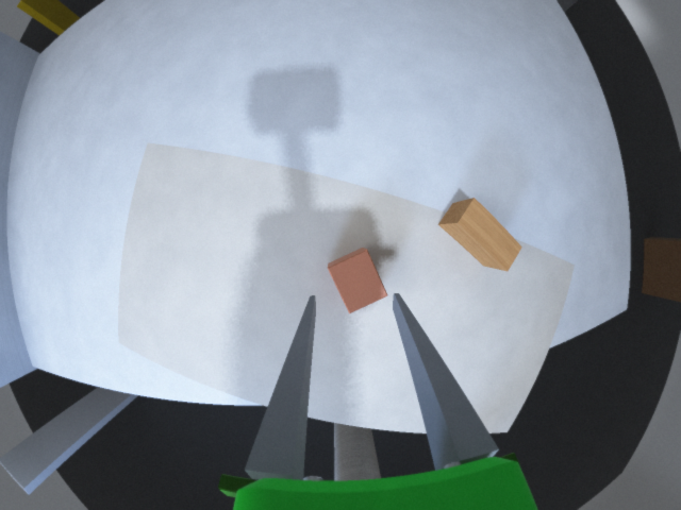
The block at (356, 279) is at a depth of 260 mm.
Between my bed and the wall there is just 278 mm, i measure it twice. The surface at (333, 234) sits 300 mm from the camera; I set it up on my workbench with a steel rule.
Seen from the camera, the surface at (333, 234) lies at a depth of 300 mm.
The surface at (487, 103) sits 291 mm from the camera.
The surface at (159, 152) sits 286 mm from the camera.
